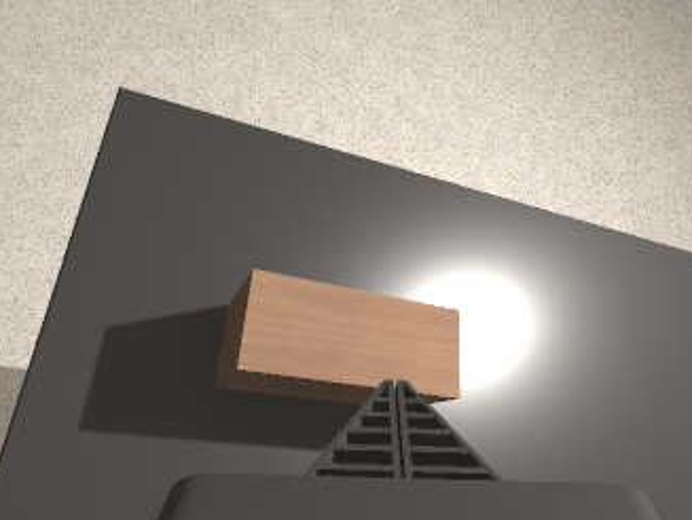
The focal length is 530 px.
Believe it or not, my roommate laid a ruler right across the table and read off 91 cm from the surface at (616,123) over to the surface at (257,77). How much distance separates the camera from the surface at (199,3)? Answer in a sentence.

The depth is 94 cm.

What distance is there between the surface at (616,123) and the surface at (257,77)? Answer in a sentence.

I get 91 cm.

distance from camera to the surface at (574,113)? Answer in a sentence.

The camera is 123 cm from the surface at (574,113).

